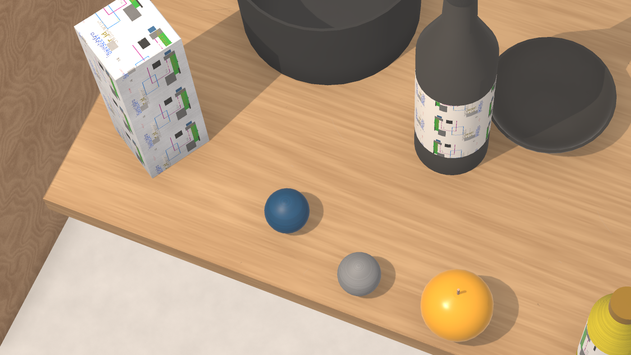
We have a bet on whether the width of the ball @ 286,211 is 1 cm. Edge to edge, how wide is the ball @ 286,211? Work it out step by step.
Depth ≈ 140.2 cm
Endpoints: (264, 211), (309, 211)
Size in pixels = 309 - 264 = 45 px
Focal length ≈ 1420 px
Real size = depth · size in pixels / focal length = 140.2 · 45 / 1420 = 4.4 cm
